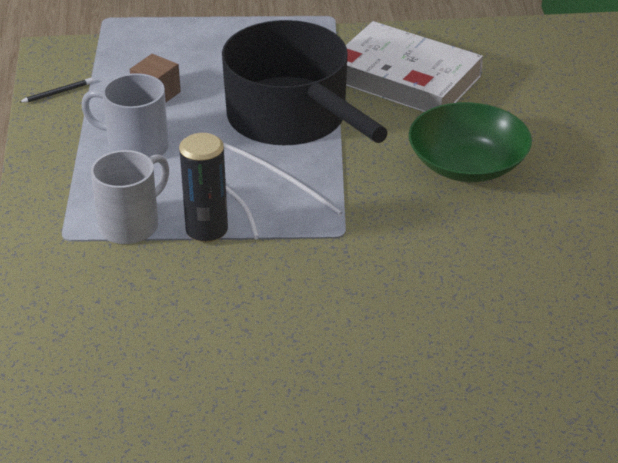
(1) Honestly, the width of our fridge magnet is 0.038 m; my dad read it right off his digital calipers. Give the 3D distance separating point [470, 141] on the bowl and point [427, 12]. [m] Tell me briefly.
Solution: My estimate is 1.7 m.
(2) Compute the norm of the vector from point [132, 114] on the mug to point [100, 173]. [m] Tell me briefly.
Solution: Estimated: 0.1 m.
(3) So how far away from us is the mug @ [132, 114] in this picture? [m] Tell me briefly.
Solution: It's roughly 1.9 m from the lens.
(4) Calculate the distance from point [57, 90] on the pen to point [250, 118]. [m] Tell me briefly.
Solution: 0.3 m
